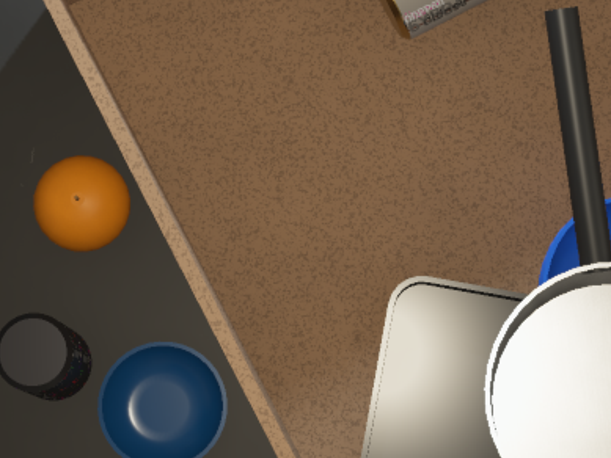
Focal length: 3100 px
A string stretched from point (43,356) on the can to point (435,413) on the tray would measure 0.3 m.
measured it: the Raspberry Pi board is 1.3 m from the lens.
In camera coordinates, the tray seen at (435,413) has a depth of 2.2 m.
